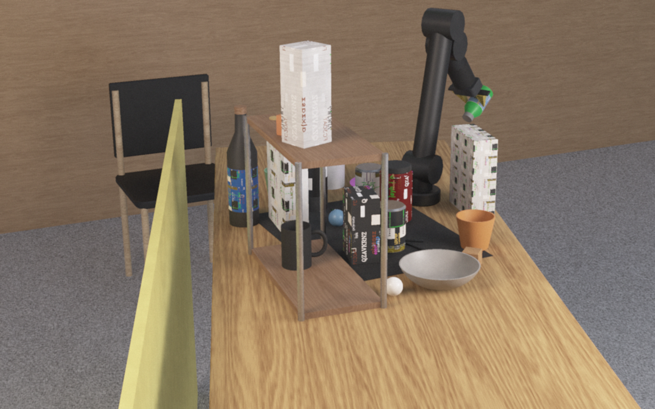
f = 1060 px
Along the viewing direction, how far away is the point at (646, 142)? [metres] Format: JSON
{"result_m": 6.53}
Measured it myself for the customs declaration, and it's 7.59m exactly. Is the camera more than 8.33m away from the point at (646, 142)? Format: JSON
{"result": false}
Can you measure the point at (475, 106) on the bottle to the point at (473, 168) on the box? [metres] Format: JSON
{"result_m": 0.43}
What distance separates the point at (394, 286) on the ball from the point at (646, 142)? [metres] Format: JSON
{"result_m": 5.46}
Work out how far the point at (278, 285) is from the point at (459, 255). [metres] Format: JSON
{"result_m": 0.48}
